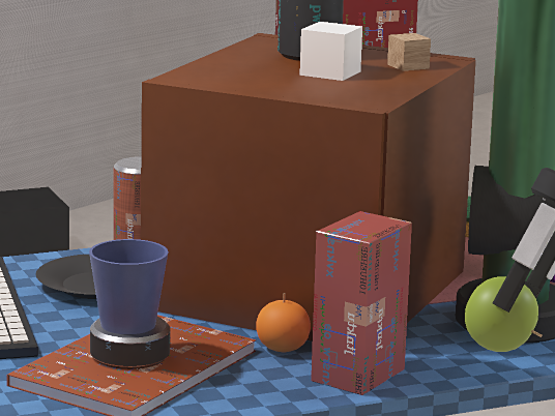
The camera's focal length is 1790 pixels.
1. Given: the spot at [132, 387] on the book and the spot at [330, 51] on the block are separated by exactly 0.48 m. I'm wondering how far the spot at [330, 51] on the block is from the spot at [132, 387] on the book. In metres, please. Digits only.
0.48
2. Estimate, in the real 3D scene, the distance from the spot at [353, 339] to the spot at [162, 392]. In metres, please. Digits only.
0.21
